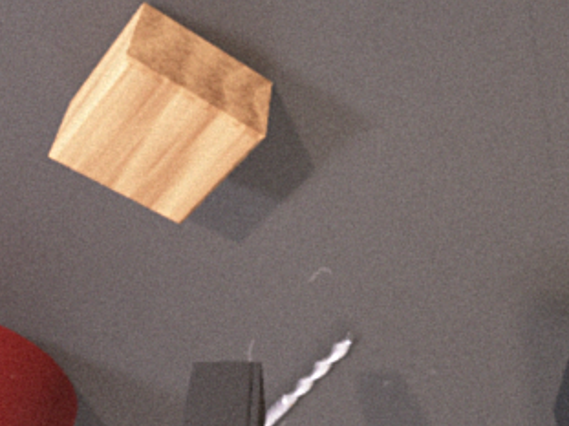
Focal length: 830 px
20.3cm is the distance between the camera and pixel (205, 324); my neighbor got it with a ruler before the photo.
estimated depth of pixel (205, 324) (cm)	20.3
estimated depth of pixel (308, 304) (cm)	19.6
